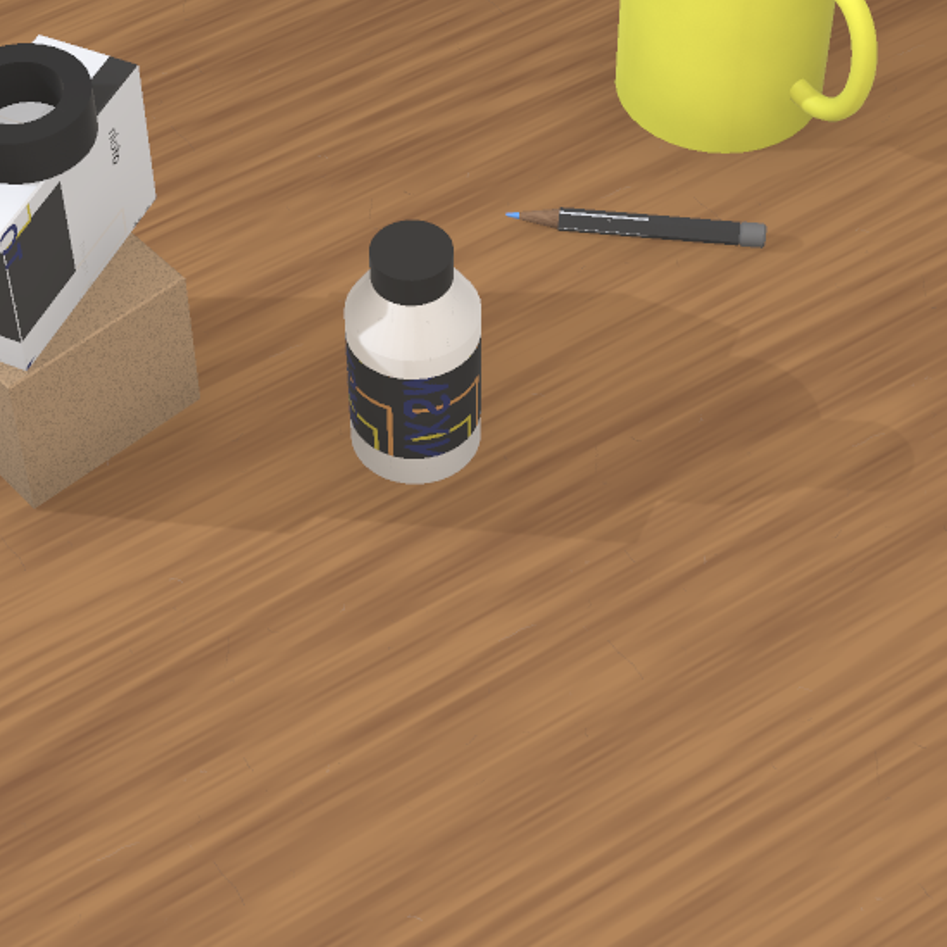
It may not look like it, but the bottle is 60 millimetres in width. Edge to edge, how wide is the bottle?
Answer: 60 millimetres
